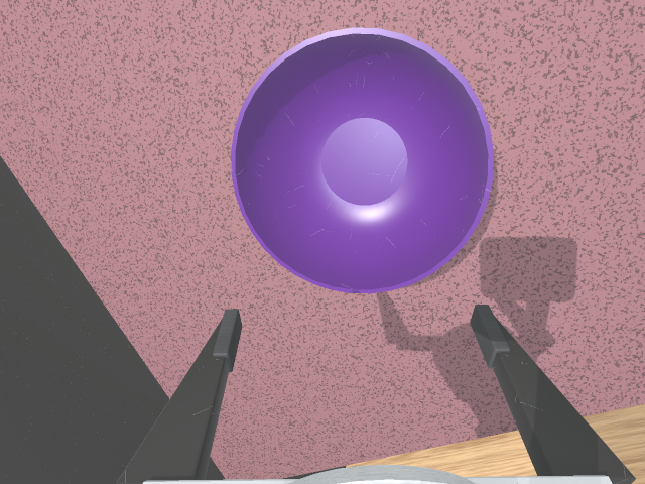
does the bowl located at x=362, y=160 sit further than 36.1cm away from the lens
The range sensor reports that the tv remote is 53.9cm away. Nope.
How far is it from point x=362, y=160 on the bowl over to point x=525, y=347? 20.3cm.
